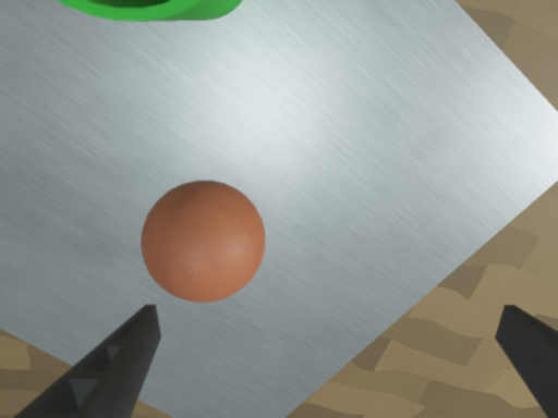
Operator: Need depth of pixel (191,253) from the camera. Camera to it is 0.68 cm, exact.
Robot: It looks closer to 16.1 cm, so I'd double-check that 0.68 cm.
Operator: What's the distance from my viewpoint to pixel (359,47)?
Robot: About 18.9 cm.
